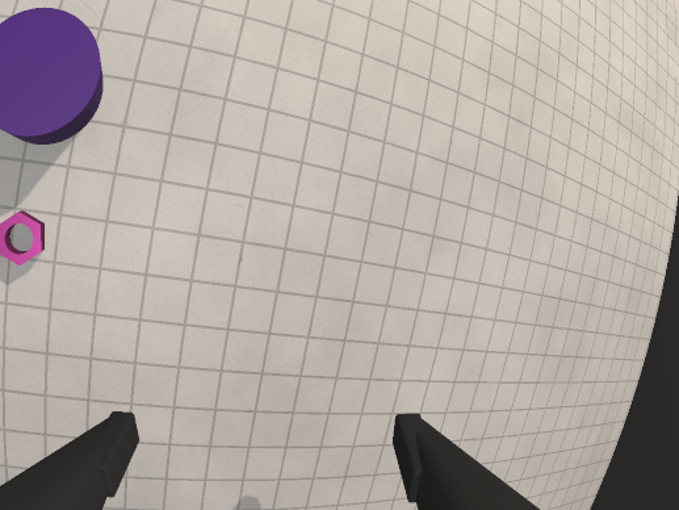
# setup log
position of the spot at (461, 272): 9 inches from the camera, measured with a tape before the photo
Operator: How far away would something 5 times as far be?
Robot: 45 inches.
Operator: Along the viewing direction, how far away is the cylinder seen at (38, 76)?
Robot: 4.6 inches.
